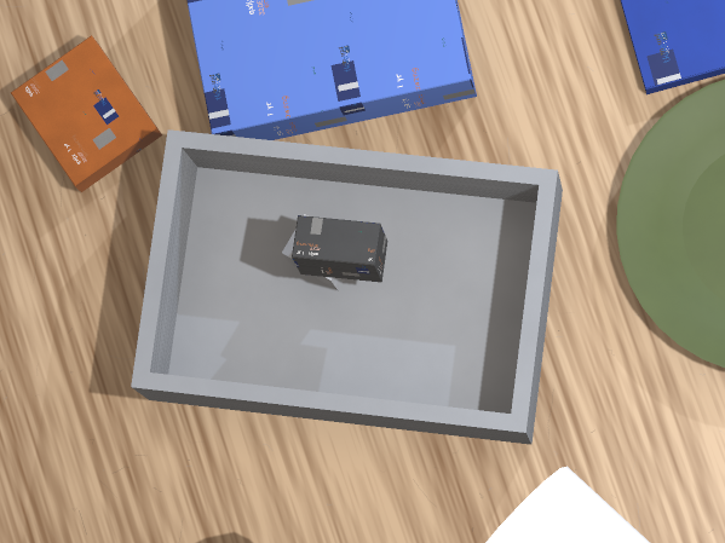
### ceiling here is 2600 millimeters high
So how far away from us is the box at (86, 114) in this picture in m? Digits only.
2.35

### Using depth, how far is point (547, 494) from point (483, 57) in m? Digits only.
0.67

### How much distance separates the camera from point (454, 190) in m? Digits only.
2.31

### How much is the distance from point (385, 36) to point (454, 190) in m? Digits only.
0.13

